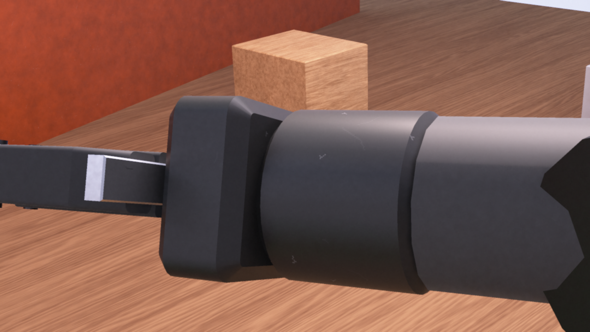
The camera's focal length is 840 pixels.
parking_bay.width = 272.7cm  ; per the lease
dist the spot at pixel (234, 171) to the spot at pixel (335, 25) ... 513cm
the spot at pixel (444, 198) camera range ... 20.5cm
